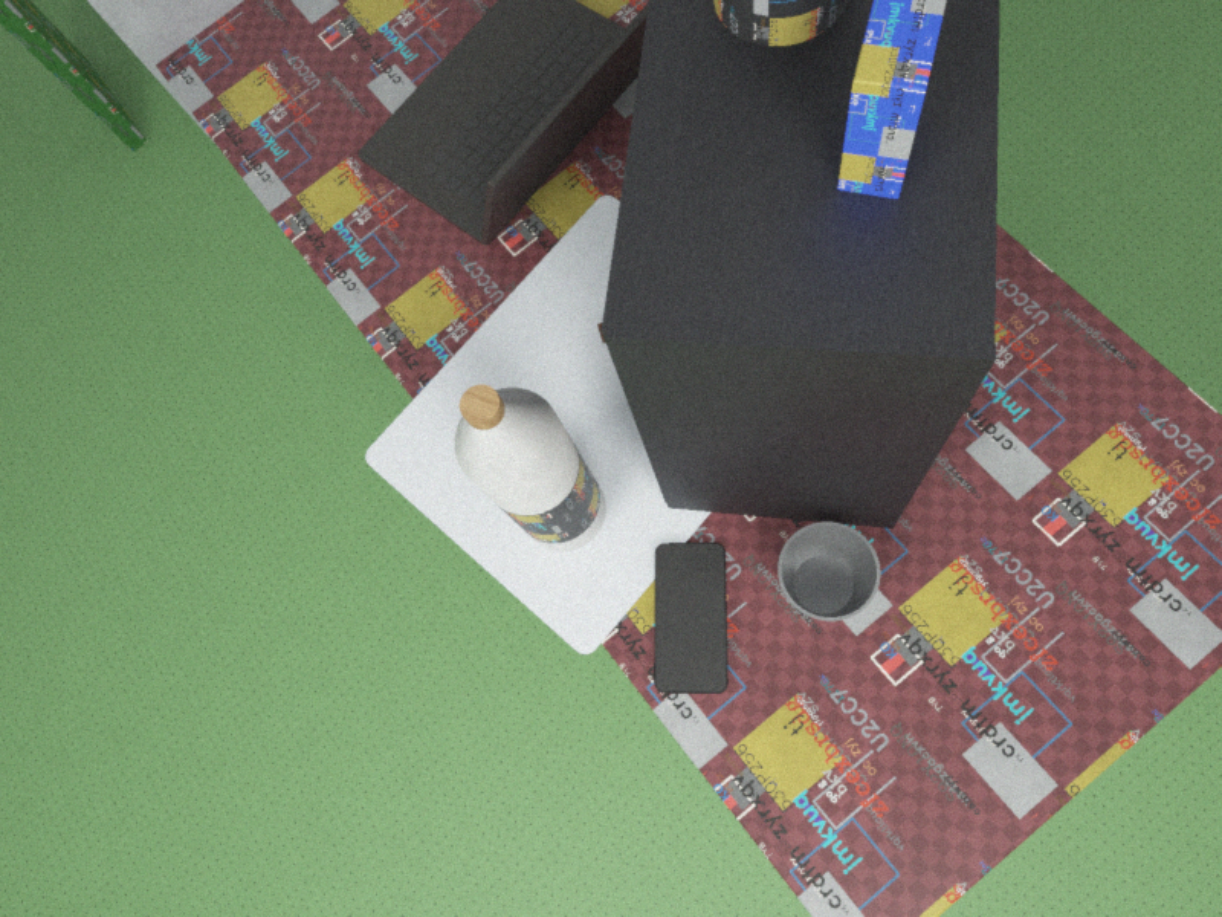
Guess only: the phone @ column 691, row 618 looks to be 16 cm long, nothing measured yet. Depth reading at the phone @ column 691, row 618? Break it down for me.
True size: about 14.4 cm
Endpoints: (691, 543), (691, 693)
Size in the image = 693 - 543 = 150 px
Focal length: about 920 px
Distance from the camera = focal length * true size / size in the image = 920 * 14.4 / 150 = 88.3 cm
